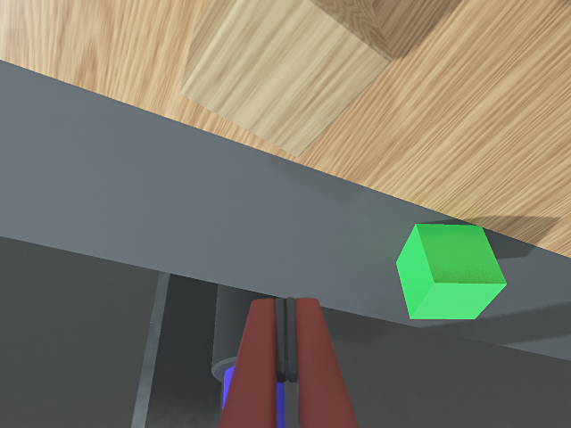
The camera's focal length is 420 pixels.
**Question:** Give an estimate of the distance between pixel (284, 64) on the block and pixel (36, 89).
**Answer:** ~5.5 inches

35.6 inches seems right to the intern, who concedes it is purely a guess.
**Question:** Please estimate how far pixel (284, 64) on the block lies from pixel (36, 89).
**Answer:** It comes to 5.5 inches.

